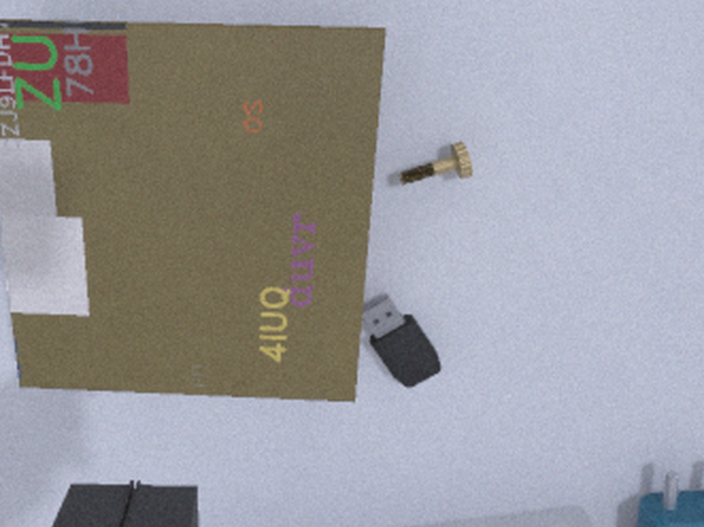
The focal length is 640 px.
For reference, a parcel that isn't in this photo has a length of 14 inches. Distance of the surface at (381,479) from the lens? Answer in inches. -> 10.5
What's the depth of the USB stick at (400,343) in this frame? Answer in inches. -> 9.3
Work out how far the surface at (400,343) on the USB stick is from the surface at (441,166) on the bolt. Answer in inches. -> 2.5
